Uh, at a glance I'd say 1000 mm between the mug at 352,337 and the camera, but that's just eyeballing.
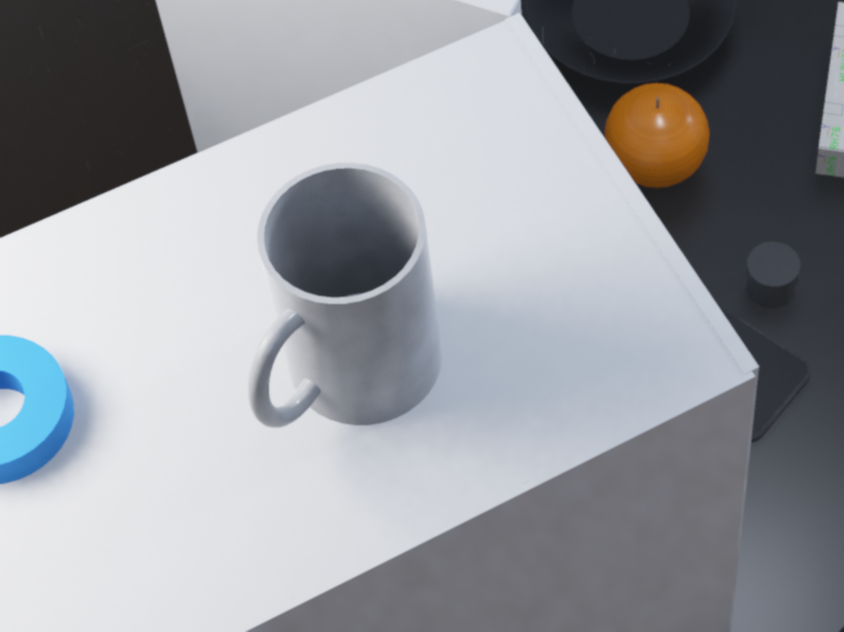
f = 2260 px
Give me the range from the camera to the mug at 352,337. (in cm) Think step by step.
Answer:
Real size ≈ 7.5 cm
Opposite edges: (269, 296), (434, 291)
Size in the image = √((434 − 269)² + (296 − 291)²) = 165 px
Depth = focal length × real size ÷ size in the image = 2260 × 7.5 ÷ 165 = 102.7 cm
